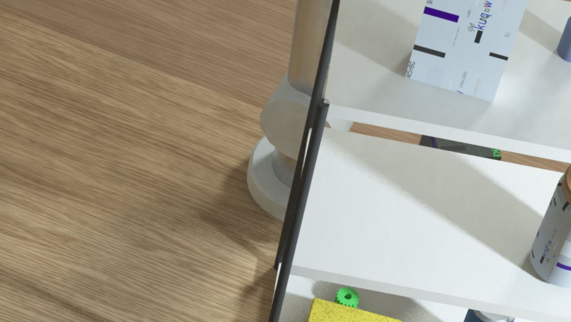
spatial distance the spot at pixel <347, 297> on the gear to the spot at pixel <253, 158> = 0.7 ft
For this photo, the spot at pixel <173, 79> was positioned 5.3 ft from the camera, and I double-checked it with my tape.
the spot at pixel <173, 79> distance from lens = 5.3 ft
